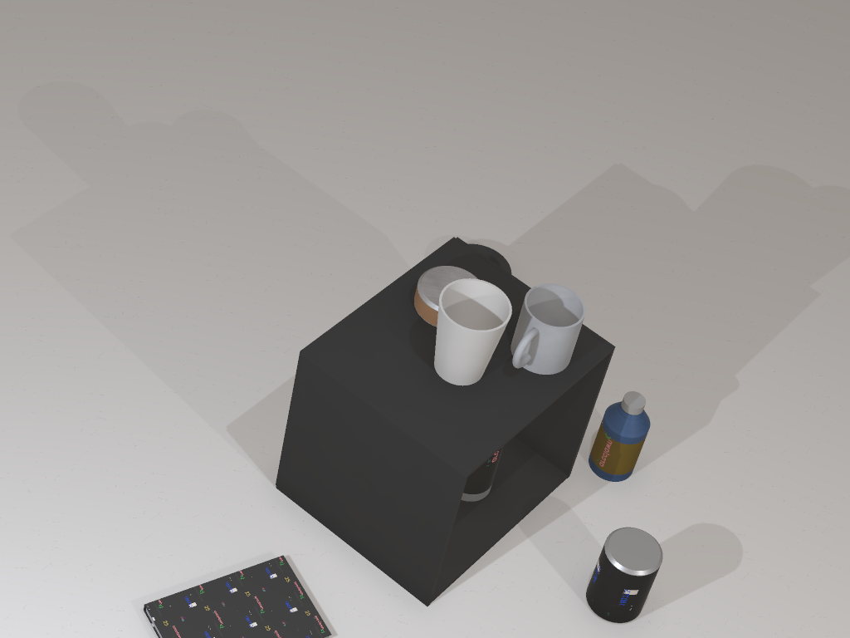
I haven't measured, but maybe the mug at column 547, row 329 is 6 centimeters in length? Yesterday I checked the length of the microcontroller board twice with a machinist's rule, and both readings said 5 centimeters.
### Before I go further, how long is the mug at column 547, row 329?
11 centimeters.

